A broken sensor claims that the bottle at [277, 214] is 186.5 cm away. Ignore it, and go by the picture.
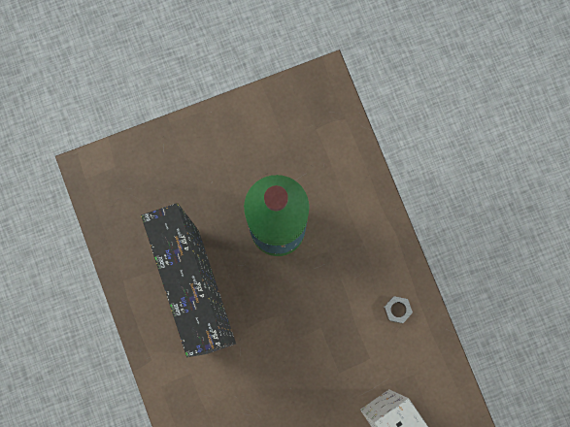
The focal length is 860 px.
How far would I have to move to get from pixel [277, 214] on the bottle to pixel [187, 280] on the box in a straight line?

14.2 cm

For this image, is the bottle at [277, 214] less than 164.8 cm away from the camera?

yes

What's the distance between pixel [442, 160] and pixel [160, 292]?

112.6 cm

